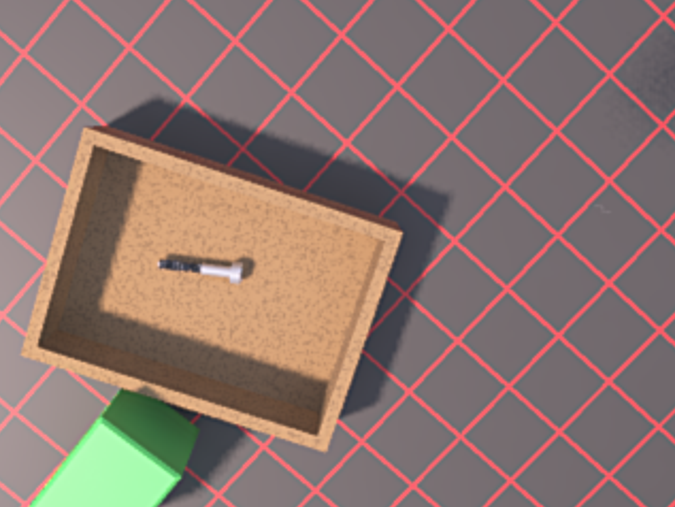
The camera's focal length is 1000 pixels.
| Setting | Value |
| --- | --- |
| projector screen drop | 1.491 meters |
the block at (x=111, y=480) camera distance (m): 0.313
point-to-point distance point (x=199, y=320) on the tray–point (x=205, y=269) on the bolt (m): 0.02
